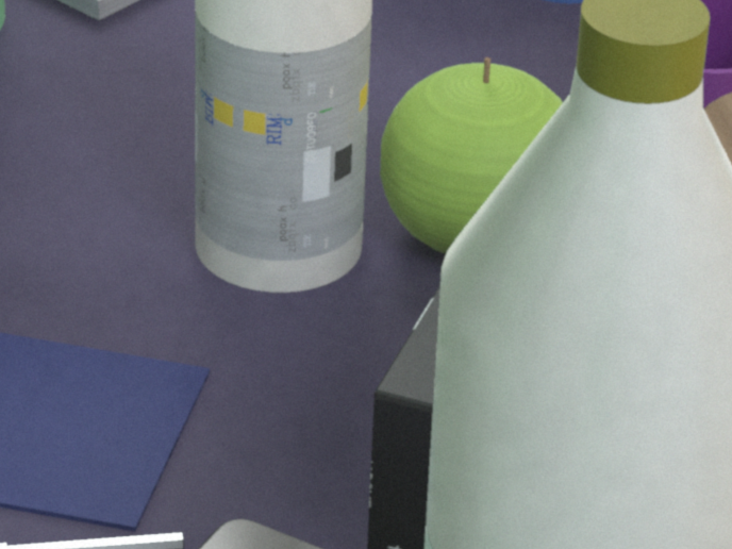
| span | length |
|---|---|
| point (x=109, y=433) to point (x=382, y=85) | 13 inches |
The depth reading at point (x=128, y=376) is 49.9 inches.
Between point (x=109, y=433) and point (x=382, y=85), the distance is 13 inches.
